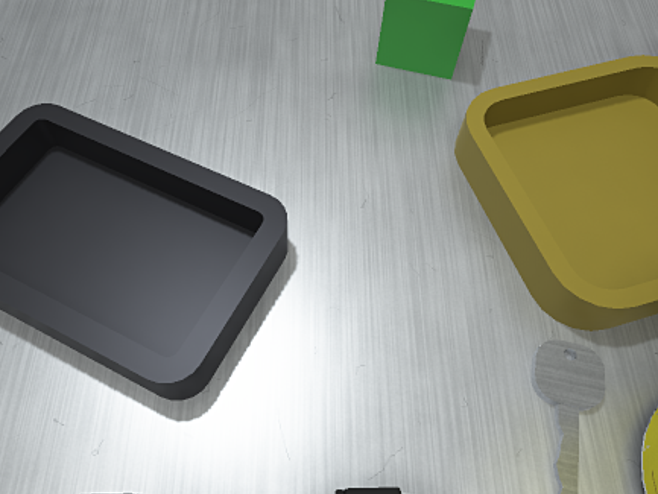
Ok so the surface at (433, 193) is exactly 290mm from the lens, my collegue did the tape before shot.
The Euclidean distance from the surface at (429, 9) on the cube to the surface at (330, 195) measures 110mm.
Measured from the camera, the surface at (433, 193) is 290mm away.
